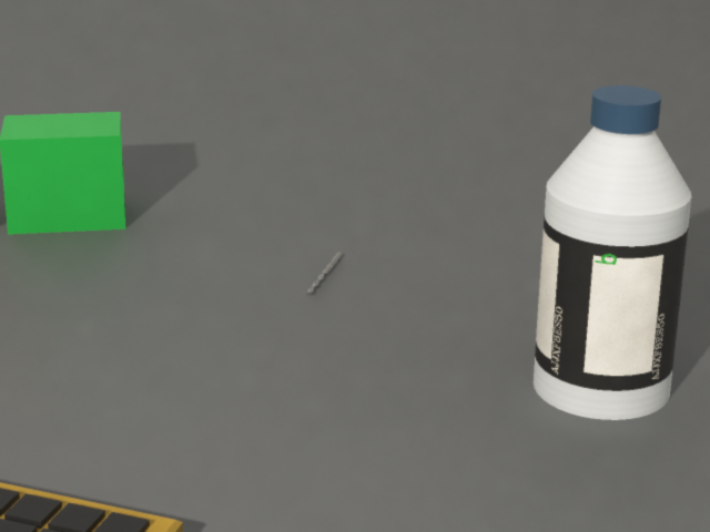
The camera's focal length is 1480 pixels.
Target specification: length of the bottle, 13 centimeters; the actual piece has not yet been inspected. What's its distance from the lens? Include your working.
Physical size ≈ 15.2 cm
Opposite edges: (602, 418), (626, 85)
Apparent size = sqrt((626 - 602)^2 + (418 - 85)^2) = 334 px
Distance = focal length * physical size / apparent size = 1480 * 15.2 / 334 = 67.4 cm
